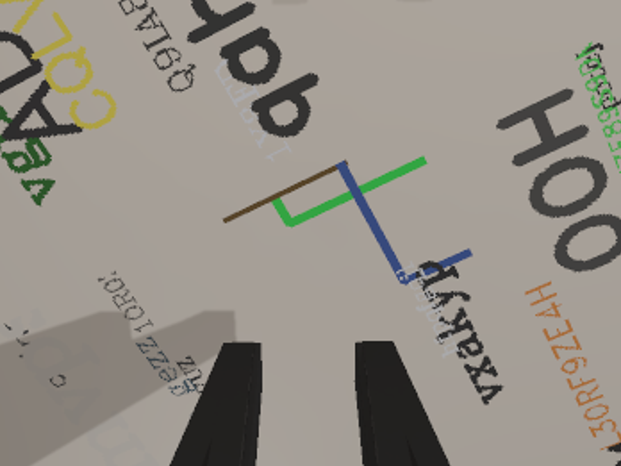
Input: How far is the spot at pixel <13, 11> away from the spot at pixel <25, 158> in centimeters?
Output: 2.4 centimeters
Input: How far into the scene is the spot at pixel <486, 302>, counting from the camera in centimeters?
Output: 13.3 centimeters
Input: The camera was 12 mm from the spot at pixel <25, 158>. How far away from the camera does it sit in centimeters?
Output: About 11.8 centimeters, going by the photo. Is 12 mm a typo?
